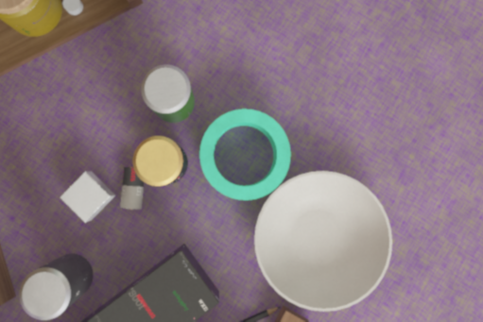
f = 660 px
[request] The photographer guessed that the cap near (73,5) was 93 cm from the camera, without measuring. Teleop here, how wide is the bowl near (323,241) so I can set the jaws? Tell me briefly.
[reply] 16 cm, roughly.
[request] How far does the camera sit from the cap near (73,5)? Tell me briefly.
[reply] Around 81.8 cm.
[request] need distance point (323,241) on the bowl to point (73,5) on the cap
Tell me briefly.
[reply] ~42.6 cm
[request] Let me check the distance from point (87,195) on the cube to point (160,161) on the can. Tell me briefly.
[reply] Around 13.6 cm, point to point.
